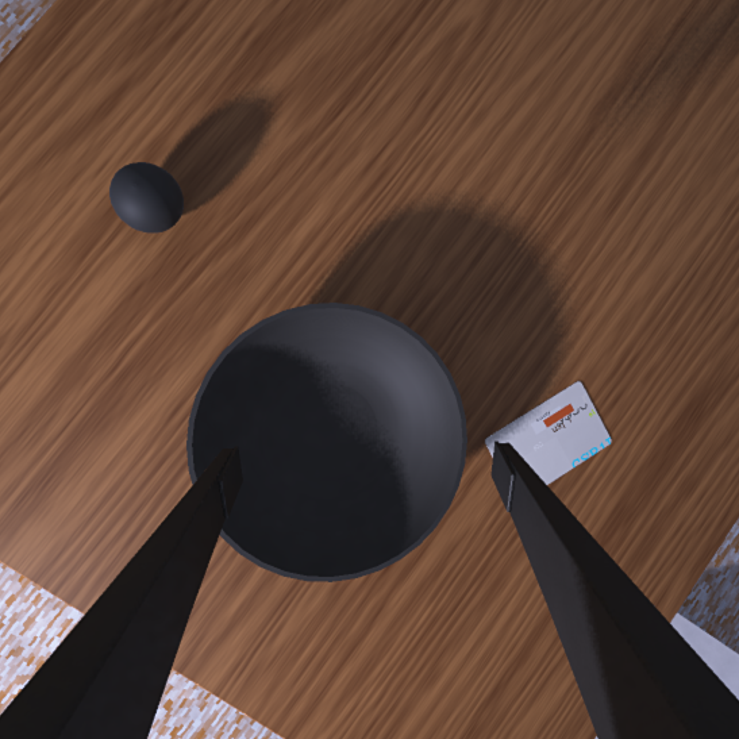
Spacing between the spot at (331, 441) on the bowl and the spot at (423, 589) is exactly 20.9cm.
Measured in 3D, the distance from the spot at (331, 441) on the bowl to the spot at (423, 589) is 20.9cm.
